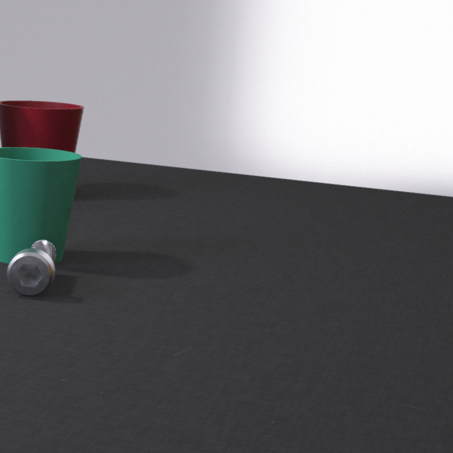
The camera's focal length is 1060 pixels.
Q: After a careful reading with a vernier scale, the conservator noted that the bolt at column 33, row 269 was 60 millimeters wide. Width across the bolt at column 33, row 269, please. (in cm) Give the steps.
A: Actual span = 6.0 cm (given)
No estimate is needed, so the answer is 6.0 cm.
